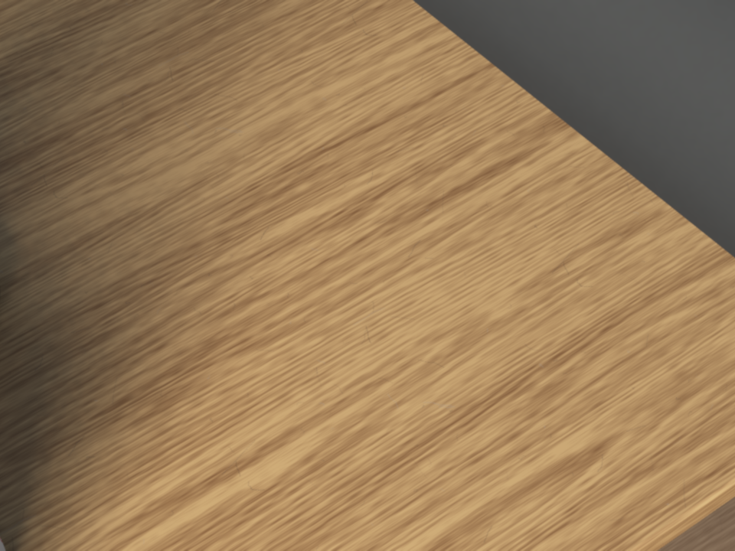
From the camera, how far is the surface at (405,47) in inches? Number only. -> 28.5
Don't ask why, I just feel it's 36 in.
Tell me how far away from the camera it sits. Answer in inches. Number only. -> 28.5
